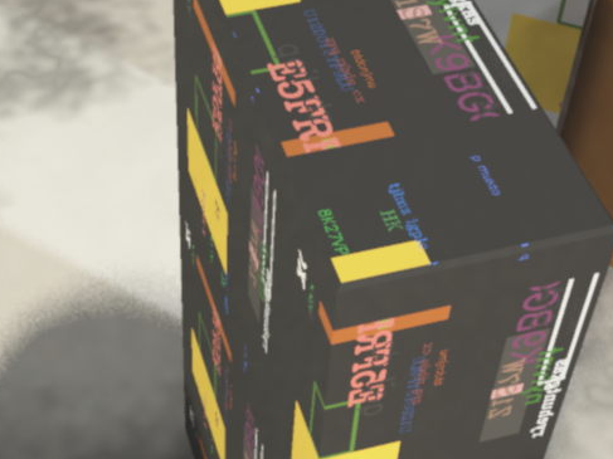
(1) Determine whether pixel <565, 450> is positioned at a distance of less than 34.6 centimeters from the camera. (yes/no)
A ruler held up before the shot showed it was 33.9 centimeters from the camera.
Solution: Yes
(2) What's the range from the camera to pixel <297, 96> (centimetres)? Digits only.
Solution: 18.7
